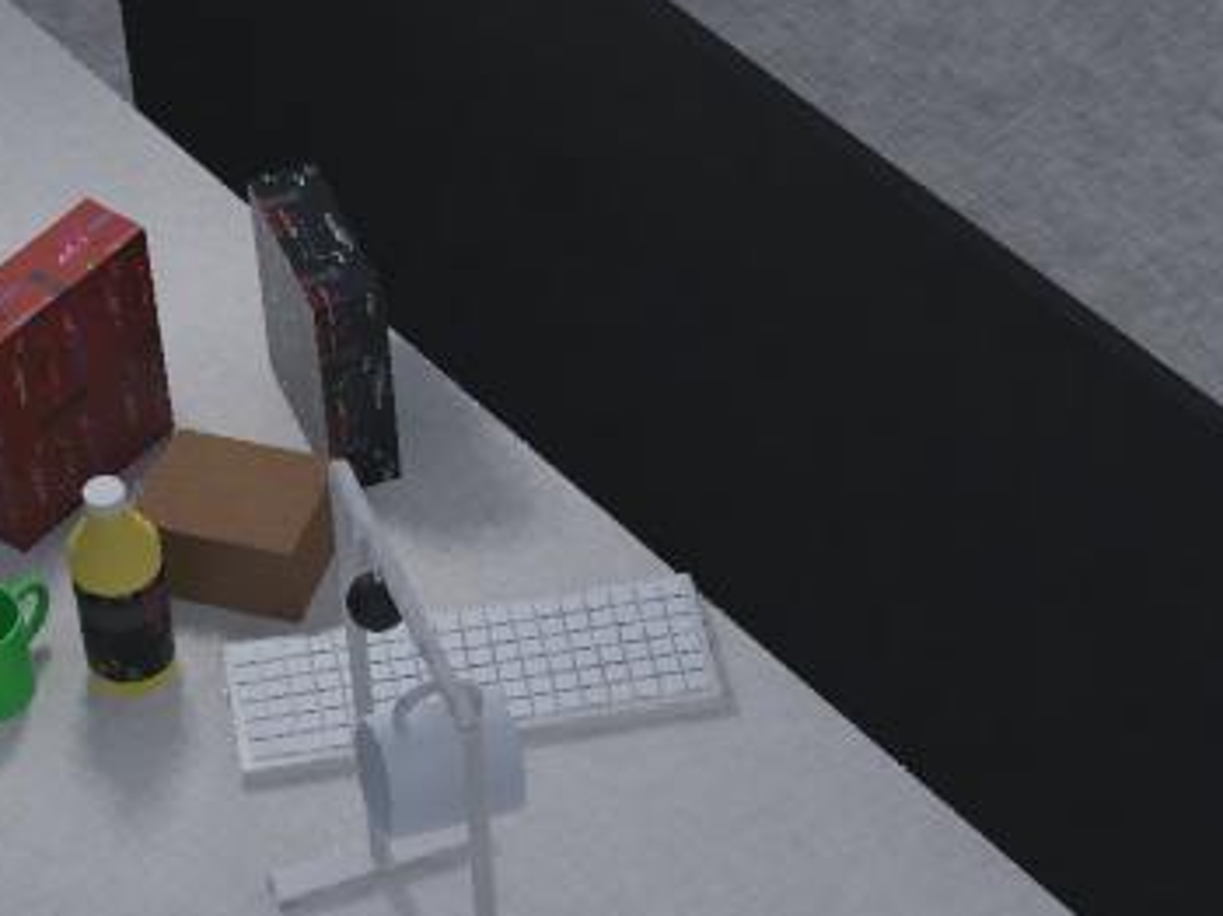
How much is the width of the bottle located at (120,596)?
About 0.07 meters
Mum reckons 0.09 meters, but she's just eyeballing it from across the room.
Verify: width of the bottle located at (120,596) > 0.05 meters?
Yes
